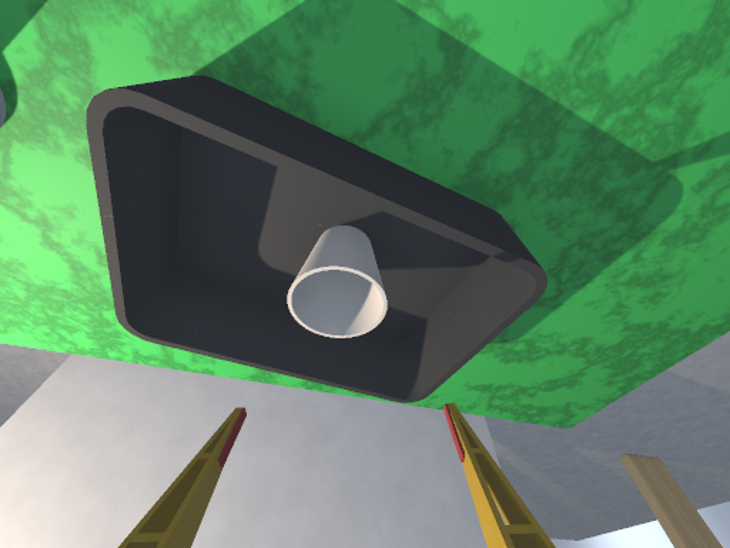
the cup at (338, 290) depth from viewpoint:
27 centimetres
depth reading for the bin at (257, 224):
26 centimetres
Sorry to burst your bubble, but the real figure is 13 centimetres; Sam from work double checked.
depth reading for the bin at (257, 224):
13 centimetres
